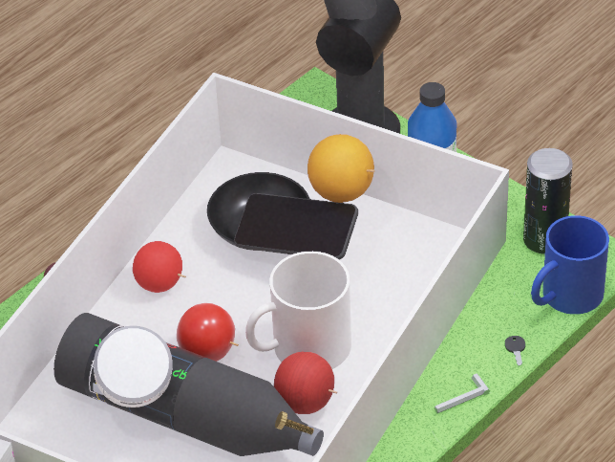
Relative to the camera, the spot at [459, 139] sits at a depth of 3.7 metres.
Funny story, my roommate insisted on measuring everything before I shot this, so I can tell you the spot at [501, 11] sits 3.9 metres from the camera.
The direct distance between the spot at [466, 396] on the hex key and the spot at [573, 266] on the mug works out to 0.2 metres.
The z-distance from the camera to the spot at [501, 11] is 3.9 metres.
